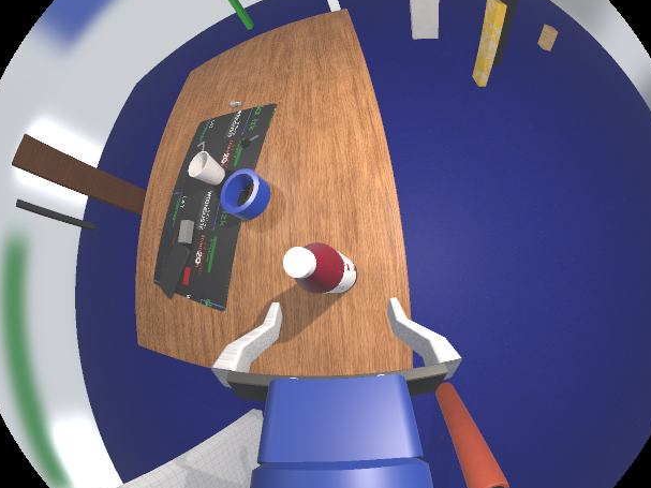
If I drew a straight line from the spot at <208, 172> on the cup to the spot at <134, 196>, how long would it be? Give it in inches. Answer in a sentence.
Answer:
From the spot at <208, 172> on the cup to the spot at <134, 196> it is 70.4 inches.
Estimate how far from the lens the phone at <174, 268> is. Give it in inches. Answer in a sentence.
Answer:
Relative to the camera, the phone at <174, 268> sits at a depth of 20.1 inches.
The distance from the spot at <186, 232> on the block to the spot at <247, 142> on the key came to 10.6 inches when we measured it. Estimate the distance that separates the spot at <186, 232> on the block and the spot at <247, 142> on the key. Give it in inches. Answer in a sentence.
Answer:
Measured in 3D, the distance from the spot at <186, 232> on the block to the spot at <247, 142> on the key is 10.6 inches.
